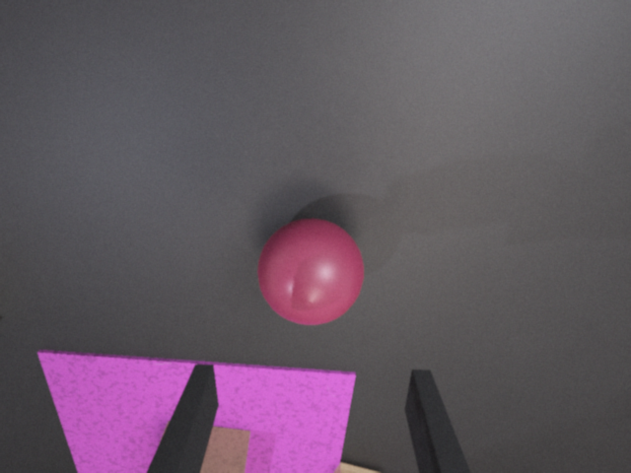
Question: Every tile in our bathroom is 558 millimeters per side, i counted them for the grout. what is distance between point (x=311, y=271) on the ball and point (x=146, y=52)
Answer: Approx. 131 millimeters

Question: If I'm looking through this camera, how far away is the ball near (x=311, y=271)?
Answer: Approx. 183 millimeters

